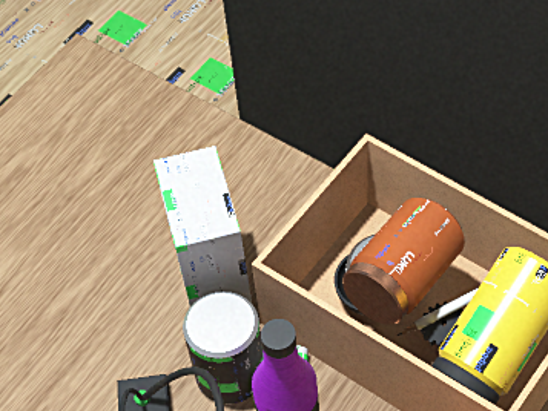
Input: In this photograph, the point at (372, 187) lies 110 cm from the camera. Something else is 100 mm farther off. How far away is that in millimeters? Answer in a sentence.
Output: It works out to 1200 mm.
